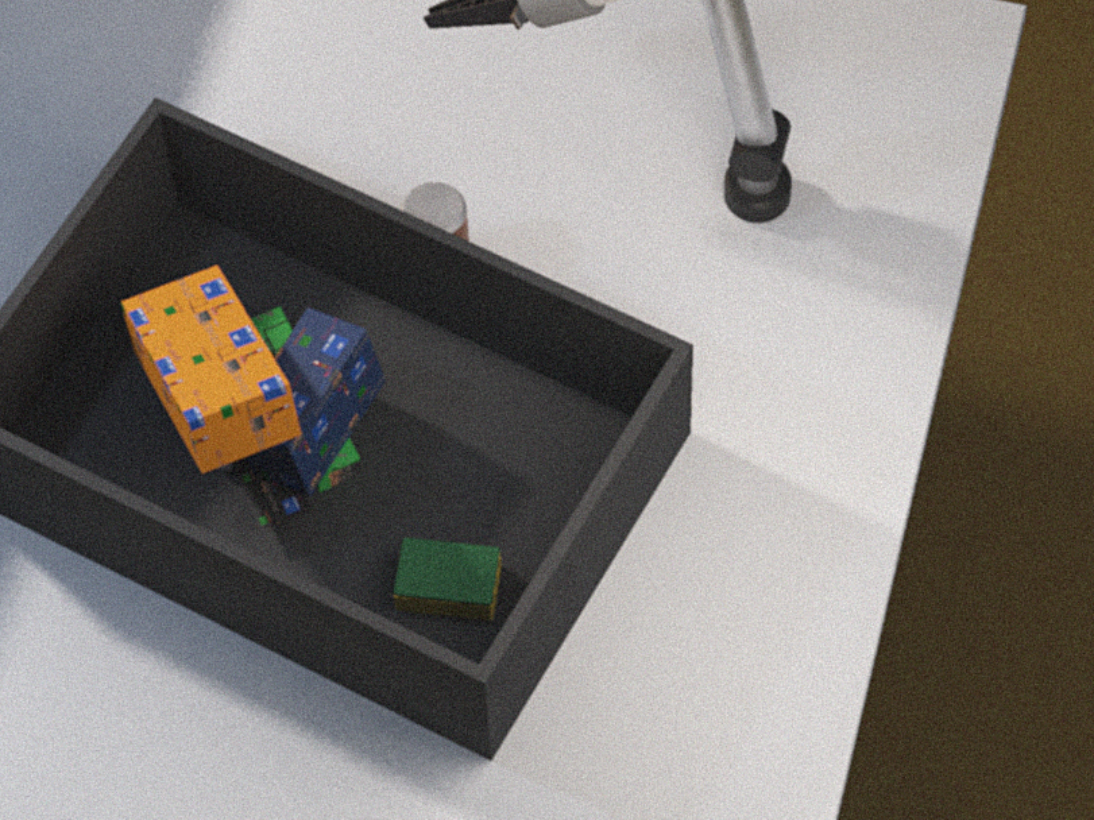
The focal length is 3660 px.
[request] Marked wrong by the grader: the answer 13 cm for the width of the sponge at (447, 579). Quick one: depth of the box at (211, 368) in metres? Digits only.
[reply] 3.44
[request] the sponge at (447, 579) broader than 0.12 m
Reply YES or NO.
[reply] NO
